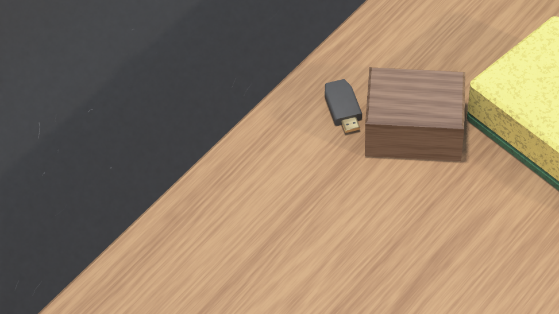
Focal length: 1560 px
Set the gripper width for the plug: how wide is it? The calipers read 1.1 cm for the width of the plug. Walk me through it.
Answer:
True size ≈ 1.1 cm (from the question)
There's nothing to calculate: the width is 1.1 cm.
